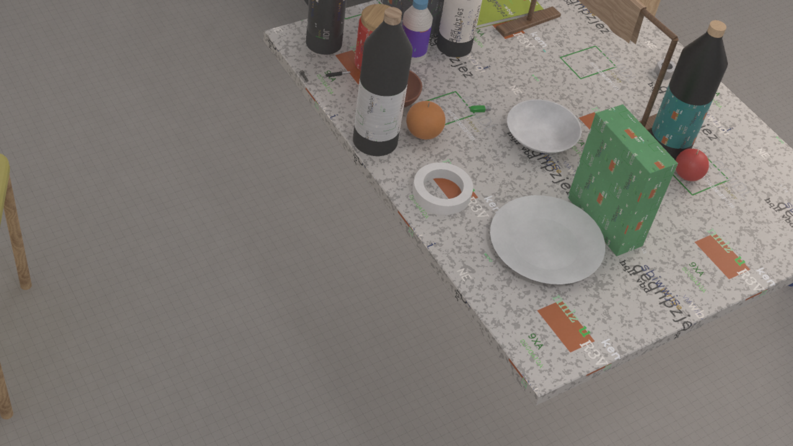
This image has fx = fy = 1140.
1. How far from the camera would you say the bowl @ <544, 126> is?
~7.5 ft.
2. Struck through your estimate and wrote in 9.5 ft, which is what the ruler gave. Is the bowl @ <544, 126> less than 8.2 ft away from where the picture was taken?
No.
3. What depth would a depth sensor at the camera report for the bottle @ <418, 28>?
~9.6 ft.
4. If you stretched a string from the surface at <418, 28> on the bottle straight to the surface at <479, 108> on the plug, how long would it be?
~0.9 ft.
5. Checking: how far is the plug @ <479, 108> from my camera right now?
~9.5 ft.
